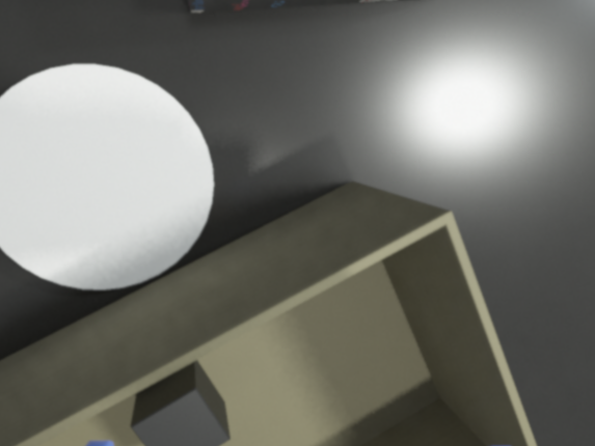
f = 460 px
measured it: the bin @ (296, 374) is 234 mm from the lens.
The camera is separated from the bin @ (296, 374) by 234 mm.
